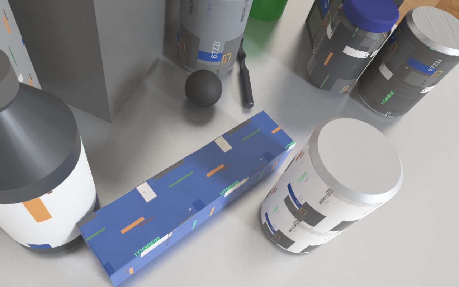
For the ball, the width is 38 millimetres.
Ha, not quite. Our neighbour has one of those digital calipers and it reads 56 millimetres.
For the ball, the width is 56 millimetres.
